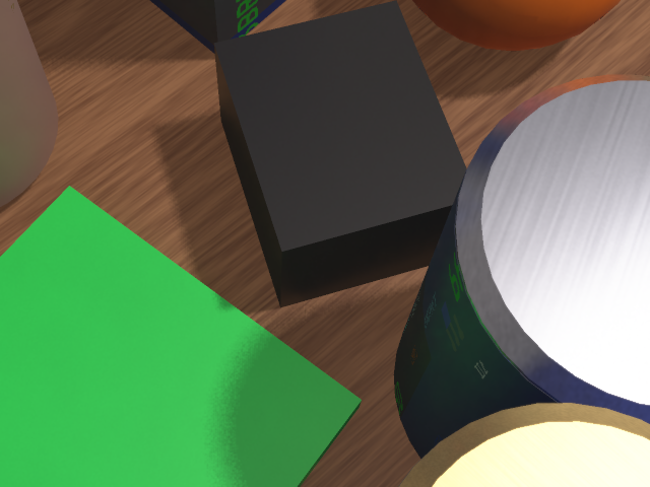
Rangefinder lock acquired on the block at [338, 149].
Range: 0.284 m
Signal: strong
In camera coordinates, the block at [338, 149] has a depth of 0.284 m.
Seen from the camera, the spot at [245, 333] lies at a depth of 0.3 m.
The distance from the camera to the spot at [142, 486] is 0.28 m.
